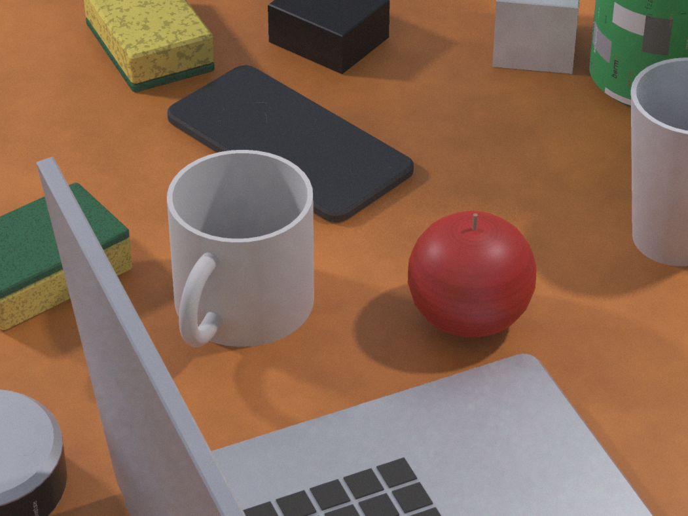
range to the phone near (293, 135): 126 centimetres
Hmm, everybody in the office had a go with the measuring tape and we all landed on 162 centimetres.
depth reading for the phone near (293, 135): 162 centimetres
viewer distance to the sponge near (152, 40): 167 centimetres
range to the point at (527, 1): 166 centimetres
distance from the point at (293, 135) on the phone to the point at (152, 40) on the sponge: 16 centimetres
